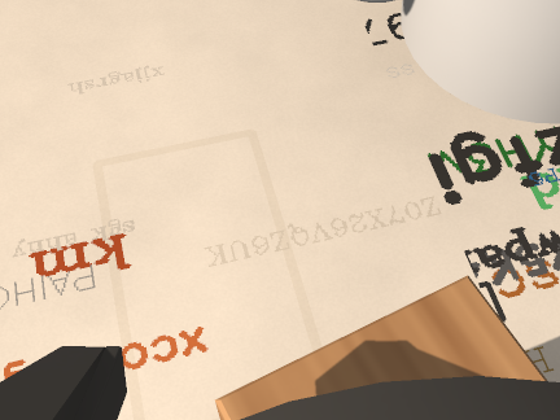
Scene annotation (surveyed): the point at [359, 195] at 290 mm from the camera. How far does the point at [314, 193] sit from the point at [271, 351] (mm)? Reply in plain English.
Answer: The point at [271, 351] and the point at [314, 193] are 63 mm apart.
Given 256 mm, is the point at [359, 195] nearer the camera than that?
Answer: no
